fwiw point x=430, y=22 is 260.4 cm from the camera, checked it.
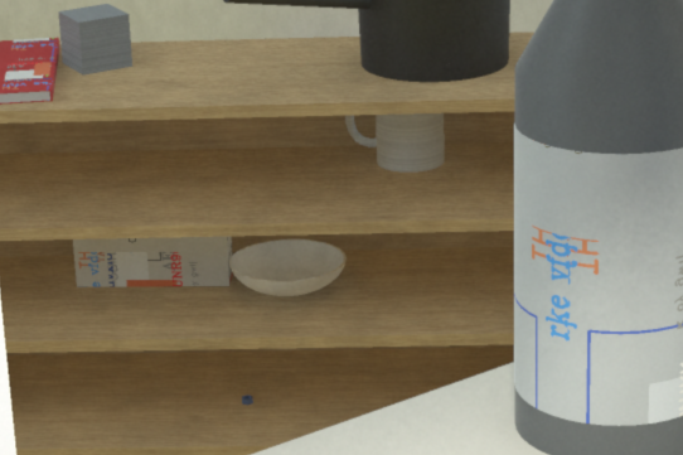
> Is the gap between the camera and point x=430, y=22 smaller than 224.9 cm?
no
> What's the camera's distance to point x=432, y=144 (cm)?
279.6 cm
